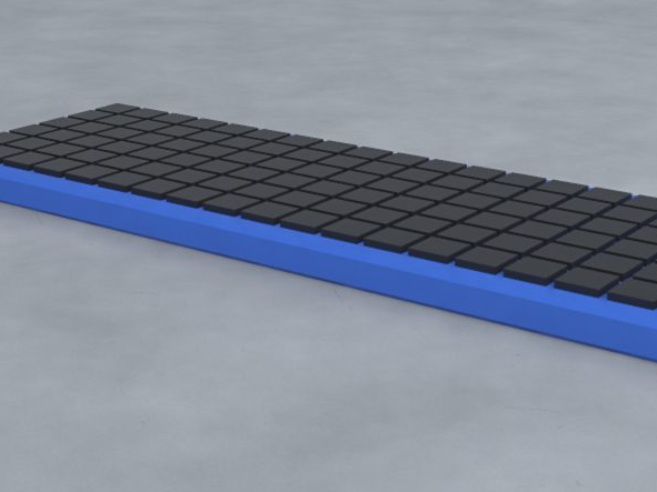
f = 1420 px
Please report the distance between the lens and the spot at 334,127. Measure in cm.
Approx. 74.5 cm.

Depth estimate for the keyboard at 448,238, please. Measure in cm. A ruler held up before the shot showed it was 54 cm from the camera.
54 cm.

